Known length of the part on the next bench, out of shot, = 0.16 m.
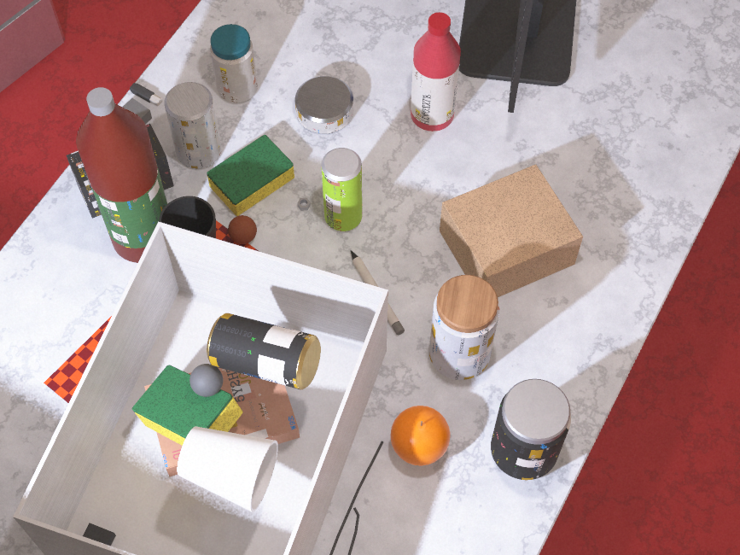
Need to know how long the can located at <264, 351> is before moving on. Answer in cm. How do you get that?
Depth ~ 141.6 cm
Opposite edges: (208, 336), (317, 365)
Apparent span = sqrt((317 - 208)**2 + (365 - 336)**2) = 113 px
Focal length ~ 1210 px
True span = depth * apparent span / focal length = 141.6 * 113 / 1210 = 13.2 cm
